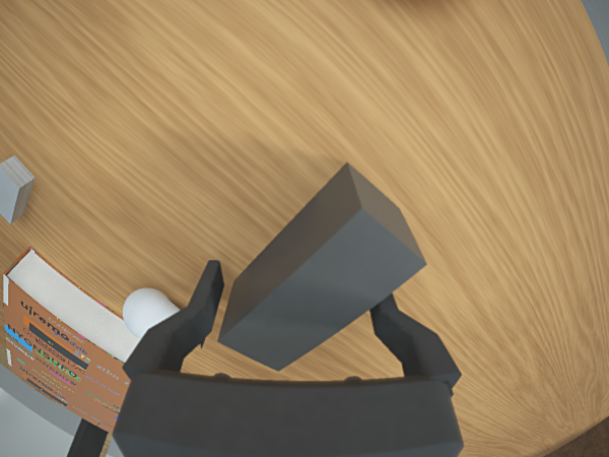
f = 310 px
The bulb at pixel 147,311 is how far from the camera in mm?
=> 147mm.
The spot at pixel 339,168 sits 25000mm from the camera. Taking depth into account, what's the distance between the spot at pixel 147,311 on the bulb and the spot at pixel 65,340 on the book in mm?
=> 85mm.
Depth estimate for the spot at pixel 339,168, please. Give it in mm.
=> I think there's been a mix-up: it looks like 130mm, not 25000mm.
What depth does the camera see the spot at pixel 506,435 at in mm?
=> 337mm.
